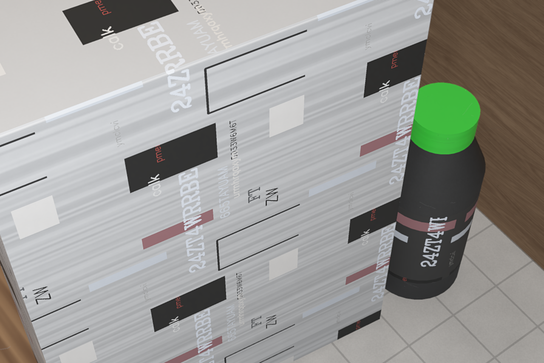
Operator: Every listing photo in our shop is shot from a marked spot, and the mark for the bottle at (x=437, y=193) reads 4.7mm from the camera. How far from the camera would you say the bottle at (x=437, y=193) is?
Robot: That 4.7mm doesn't fit this picture. I'd estimate 438mm.
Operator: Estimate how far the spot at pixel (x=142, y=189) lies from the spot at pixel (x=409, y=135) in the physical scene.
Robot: approx 114mm
